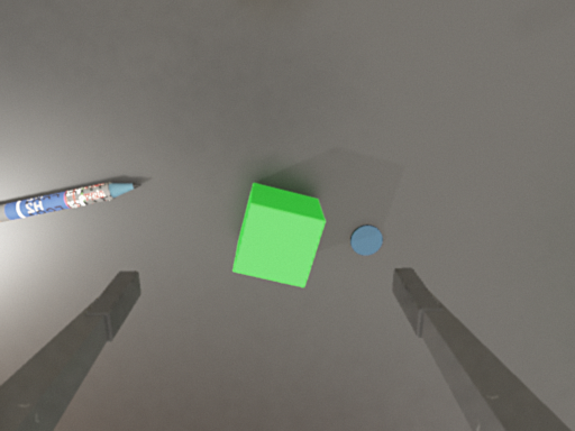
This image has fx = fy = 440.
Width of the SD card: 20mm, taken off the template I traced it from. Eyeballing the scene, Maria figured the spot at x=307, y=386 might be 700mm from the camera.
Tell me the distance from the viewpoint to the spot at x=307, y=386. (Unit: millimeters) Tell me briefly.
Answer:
It's about 303 millimeters away.
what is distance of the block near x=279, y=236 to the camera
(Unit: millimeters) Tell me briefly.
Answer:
Close to 224 millimeters.
